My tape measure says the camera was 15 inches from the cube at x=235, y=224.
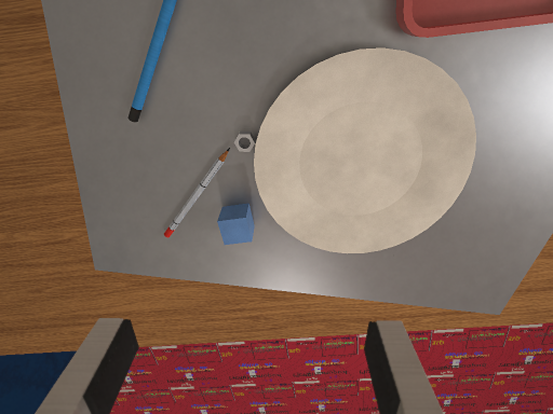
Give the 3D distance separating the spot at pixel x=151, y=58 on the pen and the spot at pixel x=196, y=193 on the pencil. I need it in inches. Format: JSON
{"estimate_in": 6}
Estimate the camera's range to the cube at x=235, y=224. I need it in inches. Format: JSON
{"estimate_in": 15}
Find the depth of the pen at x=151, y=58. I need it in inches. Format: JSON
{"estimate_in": 13}
